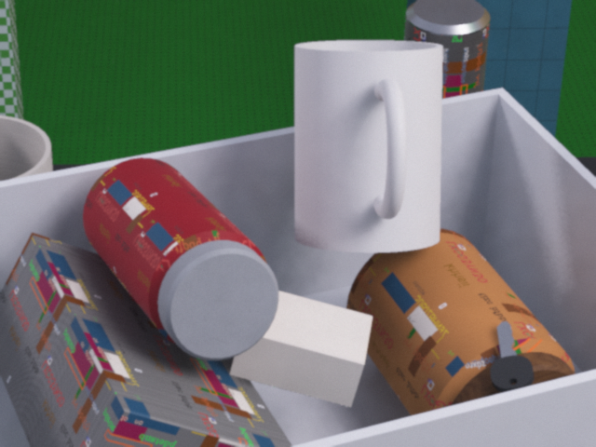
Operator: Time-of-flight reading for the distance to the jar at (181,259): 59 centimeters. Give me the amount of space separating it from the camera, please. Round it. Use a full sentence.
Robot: Along the camera's viewing axis, the jar at (181,259) is 59 centimeters out.
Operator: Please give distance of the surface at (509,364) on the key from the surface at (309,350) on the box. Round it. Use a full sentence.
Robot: A straight line from the surface at (509,364) on the key to the surface at (309,350) on the box would be 8 centimeters long.
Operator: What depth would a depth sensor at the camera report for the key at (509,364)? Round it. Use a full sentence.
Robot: The key at (509,364) sits 62 centimeters from the camera.
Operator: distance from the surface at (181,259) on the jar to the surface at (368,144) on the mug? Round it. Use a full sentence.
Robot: The distance from the surface at (181,259) on the jar to the surface at (368,144) on the mug is 10 centimeters.
